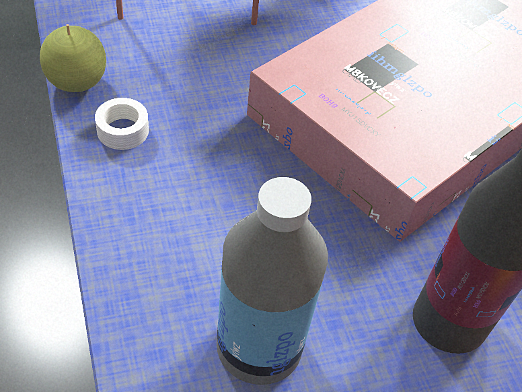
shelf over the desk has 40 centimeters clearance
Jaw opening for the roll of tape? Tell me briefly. I'd put it at 4.8 centimeters.
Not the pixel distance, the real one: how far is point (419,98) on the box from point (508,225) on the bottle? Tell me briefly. It's about 23.6 centimeters.
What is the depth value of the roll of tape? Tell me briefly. Looks like 67.6 centimeters.
